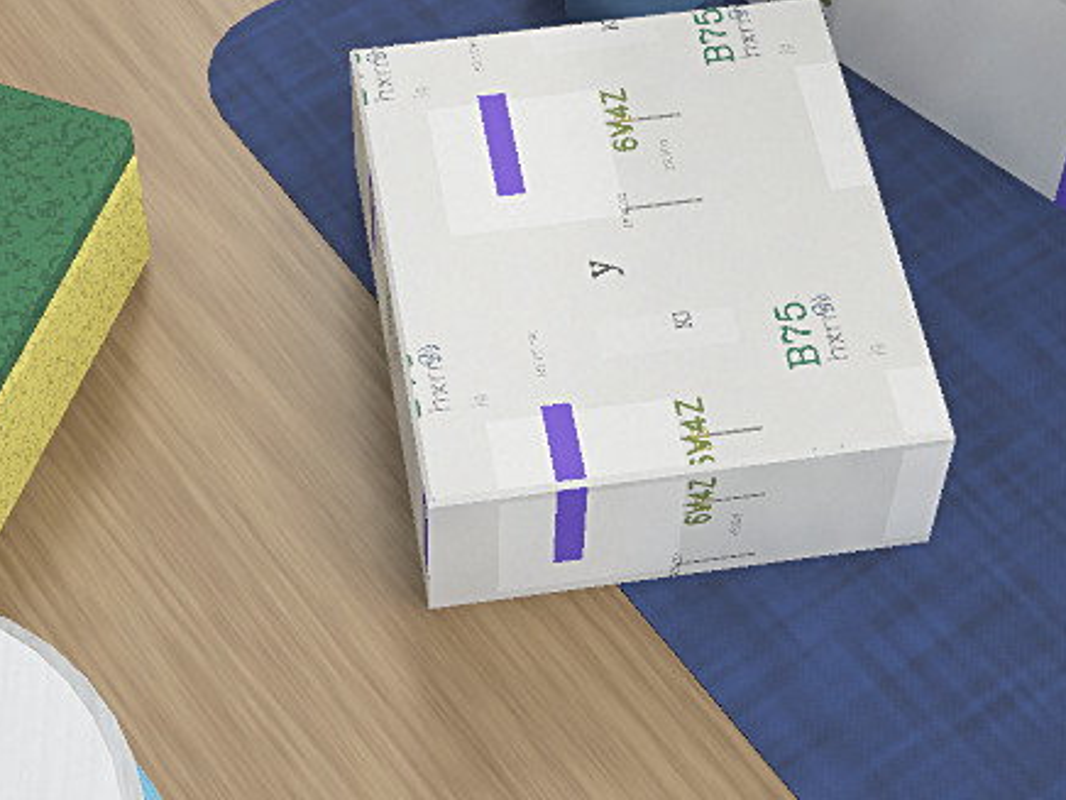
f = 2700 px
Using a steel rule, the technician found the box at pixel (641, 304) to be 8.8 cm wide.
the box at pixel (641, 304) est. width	8.8 cm
